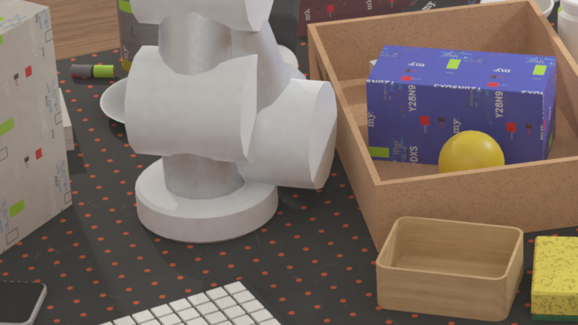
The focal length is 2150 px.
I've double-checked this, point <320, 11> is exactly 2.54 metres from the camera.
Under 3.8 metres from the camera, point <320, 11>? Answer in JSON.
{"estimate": true}
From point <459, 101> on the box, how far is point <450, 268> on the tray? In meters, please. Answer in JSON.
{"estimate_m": 0.22}
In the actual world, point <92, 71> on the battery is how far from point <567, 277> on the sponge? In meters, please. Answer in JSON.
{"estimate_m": 0.72}
